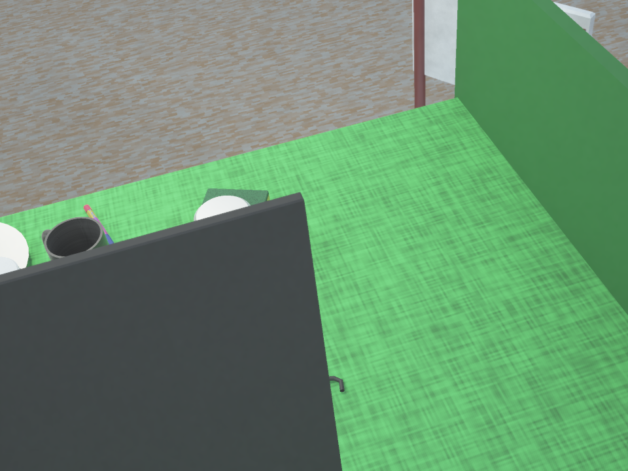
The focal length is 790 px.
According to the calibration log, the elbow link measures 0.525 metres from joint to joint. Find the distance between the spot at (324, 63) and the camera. 3.092 metres
